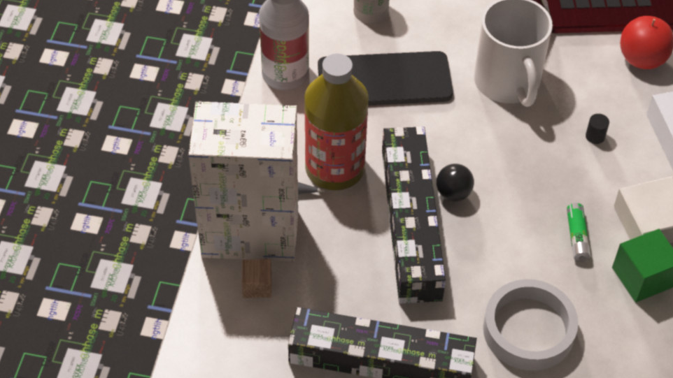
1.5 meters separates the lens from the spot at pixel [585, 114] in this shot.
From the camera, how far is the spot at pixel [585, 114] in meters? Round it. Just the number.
1.5
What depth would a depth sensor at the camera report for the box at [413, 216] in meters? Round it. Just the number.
1.4
